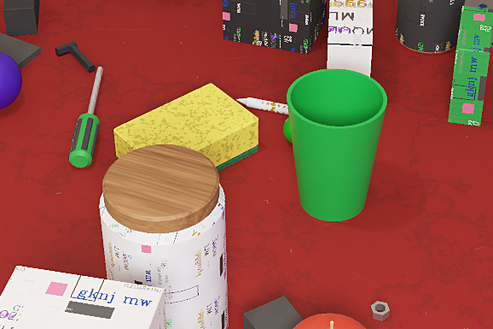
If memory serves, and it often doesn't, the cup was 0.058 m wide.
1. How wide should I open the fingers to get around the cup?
Roughly 0.068 m.
